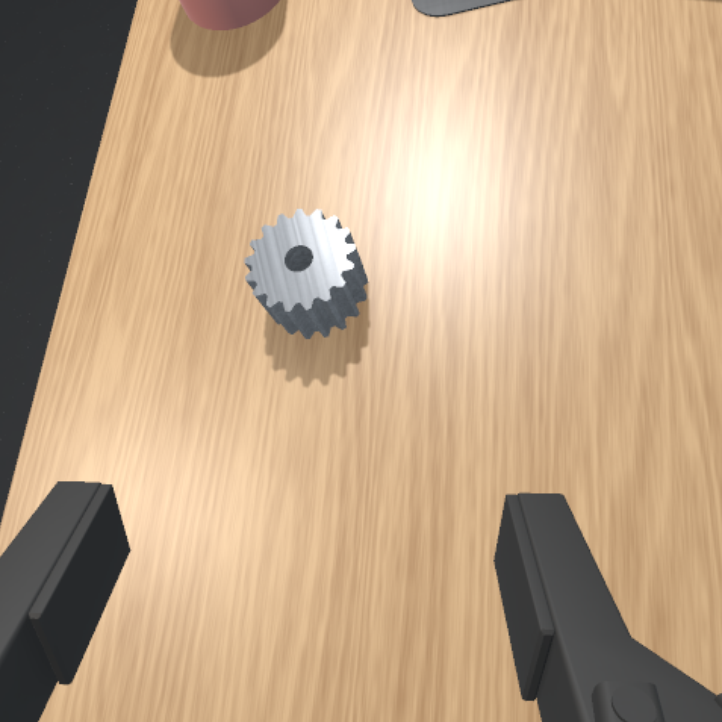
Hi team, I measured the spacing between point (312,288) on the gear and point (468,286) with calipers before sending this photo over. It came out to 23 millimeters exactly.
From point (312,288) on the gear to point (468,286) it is 23 millimeters.
